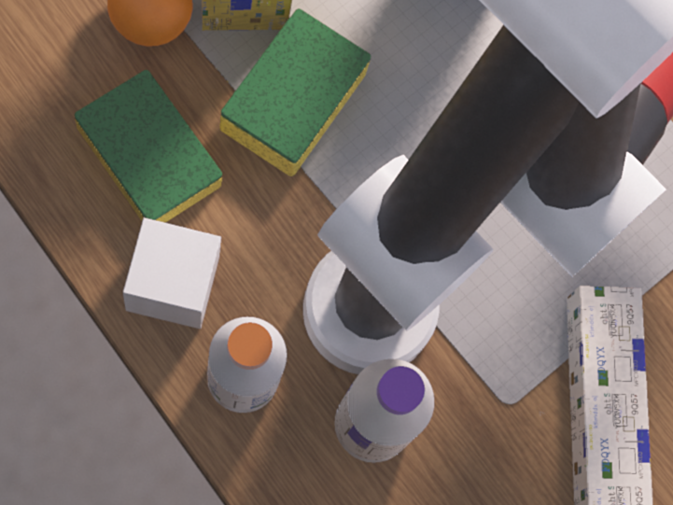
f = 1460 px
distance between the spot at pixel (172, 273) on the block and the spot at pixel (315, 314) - 10.9 centimetres.
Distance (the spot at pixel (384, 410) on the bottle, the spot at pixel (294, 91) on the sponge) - 27.9 centimetres.
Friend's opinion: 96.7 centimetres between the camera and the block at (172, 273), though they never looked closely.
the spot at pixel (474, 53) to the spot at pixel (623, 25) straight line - 52.2 centimetres.
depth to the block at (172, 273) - 104.6 centimetres.
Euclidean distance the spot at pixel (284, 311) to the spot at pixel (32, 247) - 90.1 centimetres.
